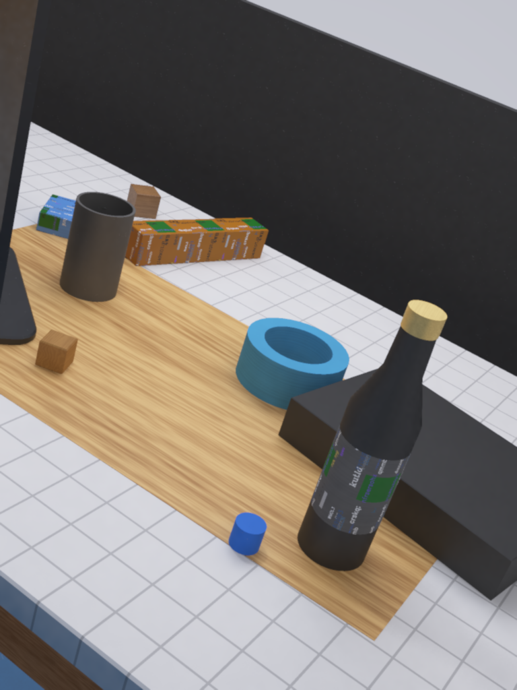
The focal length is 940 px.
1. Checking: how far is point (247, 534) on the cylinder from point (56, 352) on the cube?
The distance is about 28 centimetres.
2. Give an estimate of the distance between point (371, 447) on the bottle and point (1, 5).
The distance is about 44.3 centimetres.
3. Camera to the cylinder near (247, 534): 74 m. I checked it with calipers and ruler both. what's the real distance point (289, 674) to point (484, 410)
About 52.1 centimetres.
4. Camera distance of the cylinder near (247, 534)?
I think there's been a mix-up: it looks like 74.3 centimetres, not 74 m.
